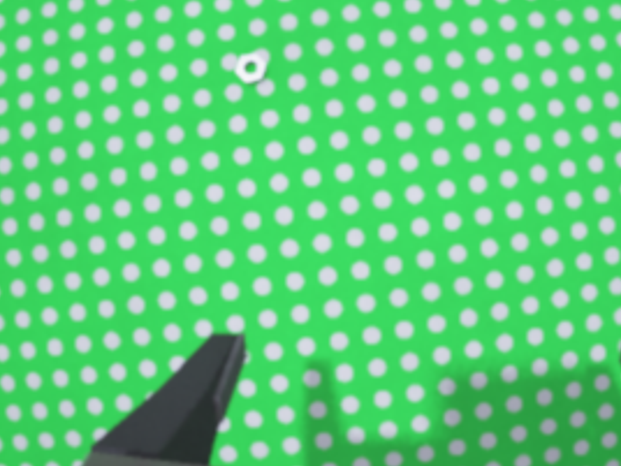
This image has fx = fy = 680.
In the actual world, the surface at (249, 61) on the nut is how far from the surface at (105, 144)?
About 0.065 m.
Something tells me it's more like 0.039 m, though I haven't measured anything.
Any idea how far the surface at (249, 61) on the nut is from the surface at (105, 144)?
Somewhere around 0.065 m.
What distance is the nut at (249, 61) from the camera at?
0.254 m from the camera.
